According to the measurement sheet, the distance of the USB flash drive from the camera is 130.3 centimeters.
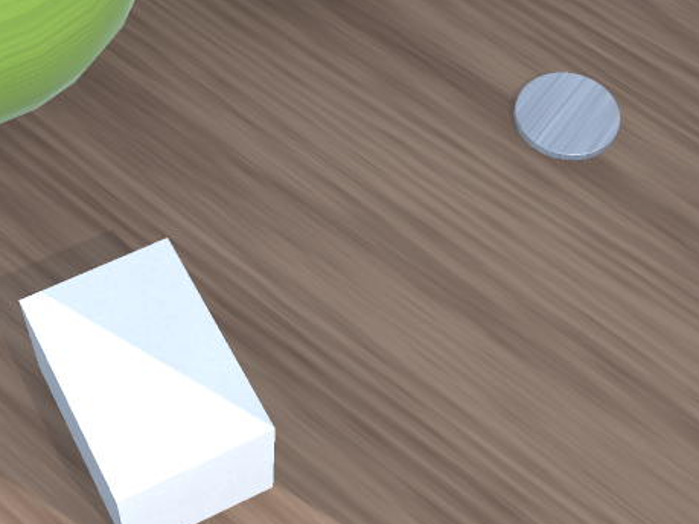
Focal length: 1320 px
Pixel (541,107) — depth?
Roughly 26.1 centimeters.
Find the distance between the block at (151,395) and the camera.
20 centimeters from the camera.
